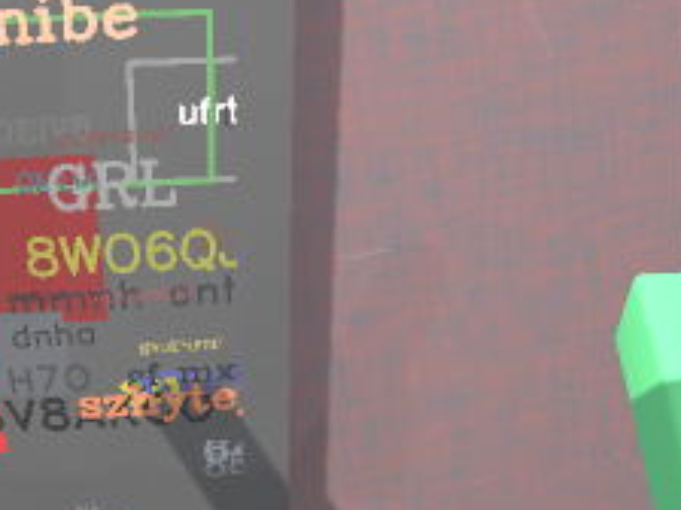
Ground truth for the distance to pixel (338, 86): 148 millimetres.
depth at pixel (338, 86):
148 millimetres.
